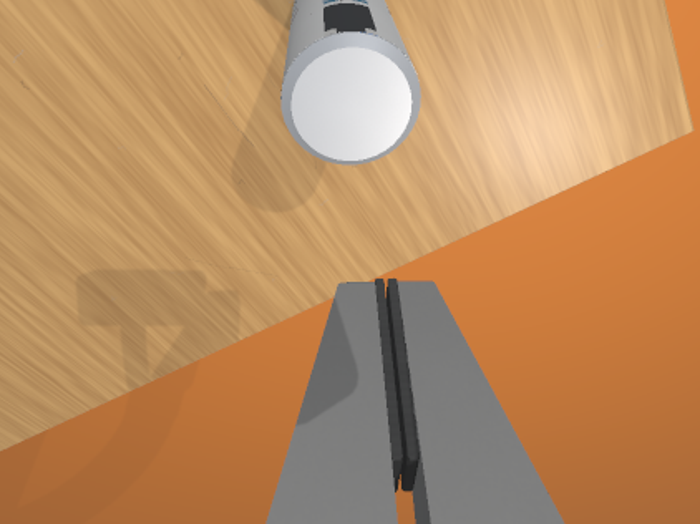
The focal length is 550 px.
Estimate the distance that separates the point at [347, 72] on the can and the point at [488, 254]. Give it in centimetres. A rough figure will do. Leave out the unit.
125
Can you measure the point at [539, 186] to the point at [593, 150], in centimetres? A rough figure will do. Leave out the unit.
4
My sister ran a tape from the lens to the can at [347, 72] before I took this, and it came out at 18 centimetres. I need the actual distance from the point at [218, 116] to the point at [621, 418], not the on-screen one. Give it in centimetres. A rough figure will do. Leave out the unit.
178
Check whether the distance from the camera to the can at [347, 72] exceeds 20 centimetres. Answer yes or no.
no
